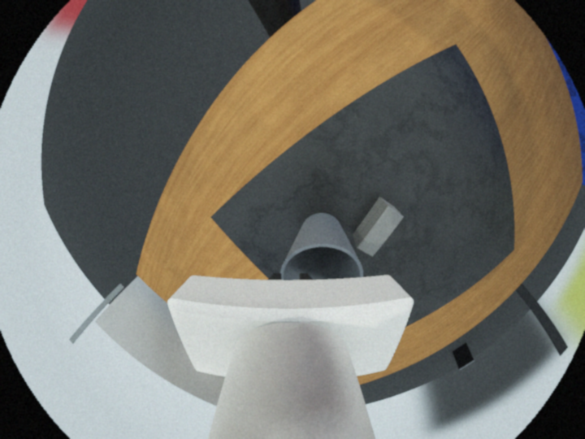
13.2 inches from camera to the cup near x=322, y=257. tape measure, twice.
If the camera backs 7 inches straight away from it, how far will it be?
20.2 inches.
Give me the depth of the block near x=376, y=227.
11 inches.
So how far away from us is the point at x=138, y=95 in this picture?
46.1 inches.
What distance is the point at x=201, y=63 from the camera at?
41.5 inches.
